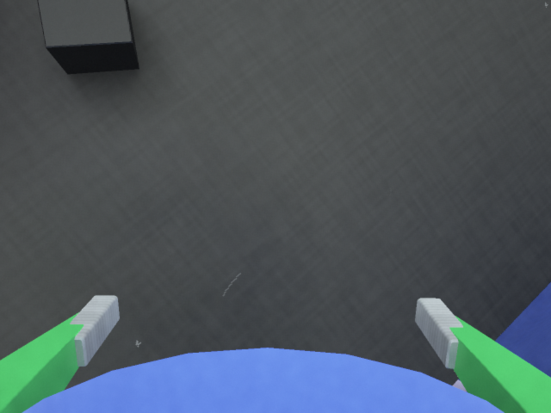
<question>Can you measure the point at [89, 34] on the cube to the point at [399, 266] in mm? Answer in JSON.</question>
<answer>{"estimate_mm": 174}</answer>
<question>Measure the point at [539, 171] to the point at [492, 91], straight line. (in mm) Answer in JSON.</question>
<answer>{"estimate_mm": 55}</answer>
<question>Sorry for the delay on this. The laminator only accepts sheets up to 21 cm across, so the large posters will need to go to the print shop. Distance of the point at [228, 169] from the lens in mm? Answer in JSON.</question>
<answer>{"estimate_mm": 183}</answer>
